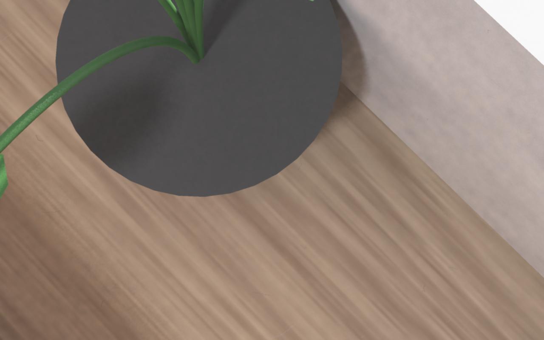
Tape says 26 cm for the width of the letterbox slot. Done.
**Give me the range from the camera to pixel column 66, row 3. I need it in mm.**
Estimated at 608 mm.

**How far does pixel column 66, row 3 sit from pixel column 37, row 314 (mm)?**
Roughly 186 mm.

